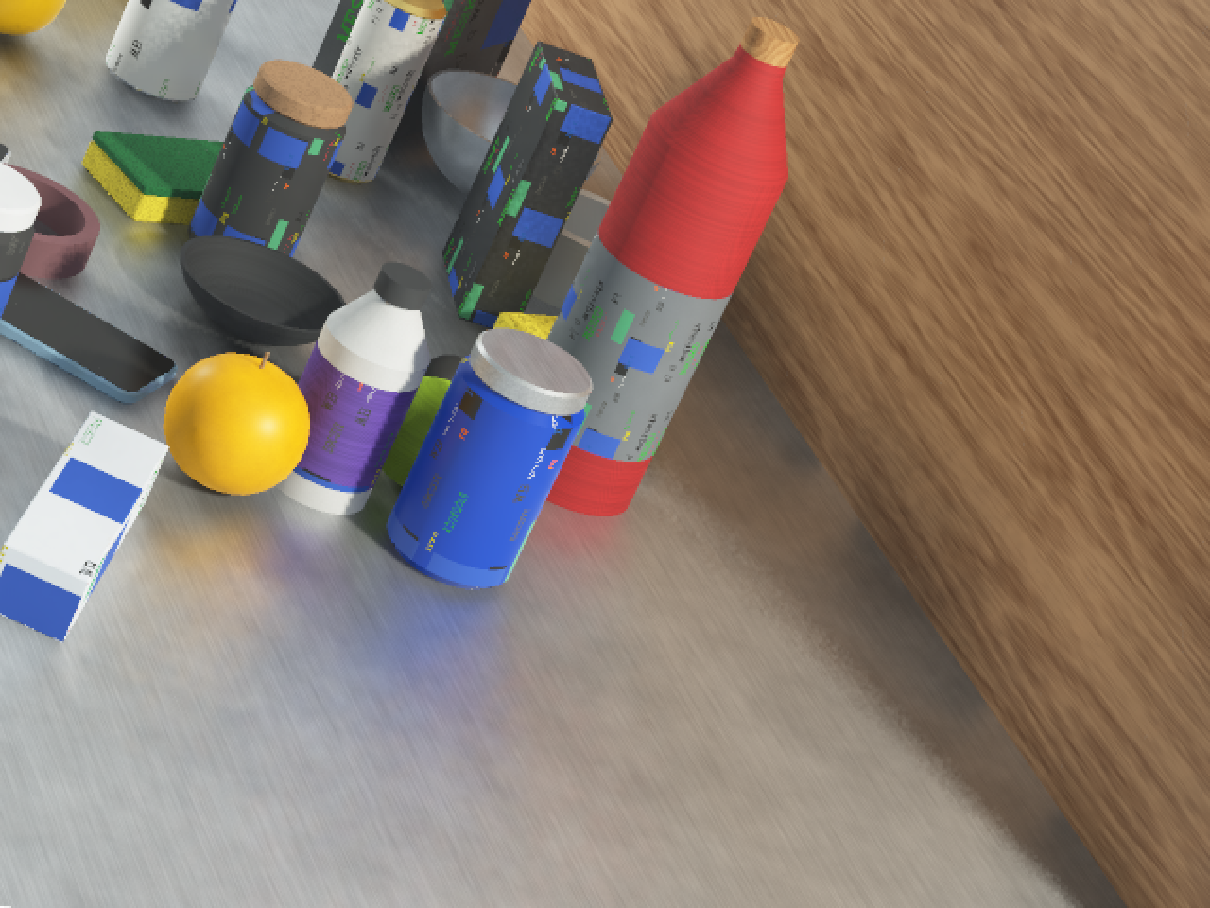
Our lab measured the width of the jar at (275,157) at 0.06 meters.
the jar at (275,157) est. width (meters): 0.06
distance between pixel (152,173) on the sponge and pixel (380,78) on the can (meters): 0.2
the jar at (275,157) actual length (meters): 0.1
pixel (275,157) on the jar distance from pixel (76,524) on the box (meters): 0.42
